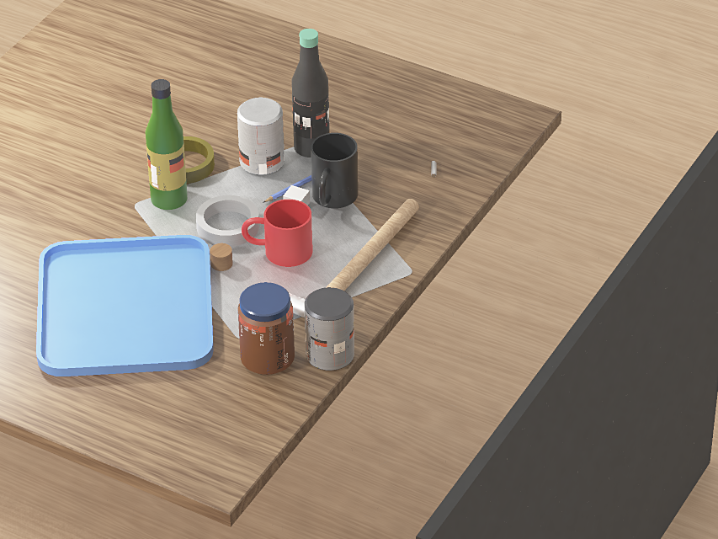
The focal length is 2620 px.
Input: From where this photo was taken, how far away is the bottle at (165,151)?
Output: around 13.7 ft
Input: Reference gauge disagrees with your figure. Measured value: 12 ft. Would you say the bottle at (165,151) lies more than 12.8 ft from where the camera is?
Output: no
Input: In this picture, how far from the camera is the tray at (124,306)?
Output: around 11.7 ft
